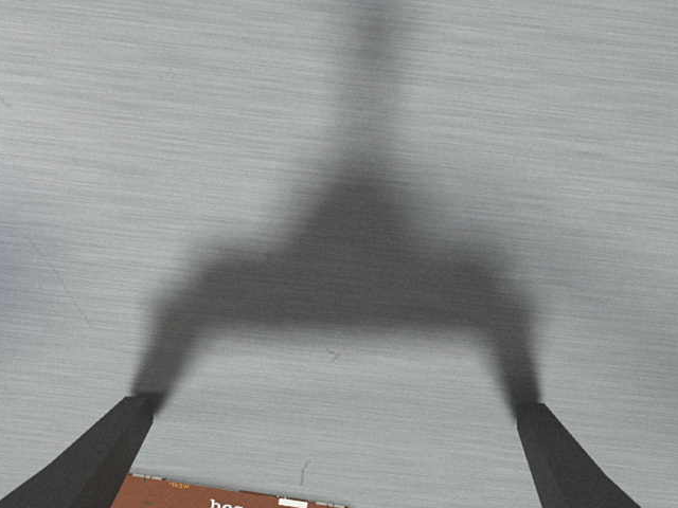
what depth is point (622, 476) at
6.1 inches.
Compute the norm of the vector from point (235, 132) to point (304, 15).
1.2 inches.
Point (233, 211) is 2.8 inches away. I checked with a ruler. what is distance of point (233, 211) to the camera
2.8 inches.
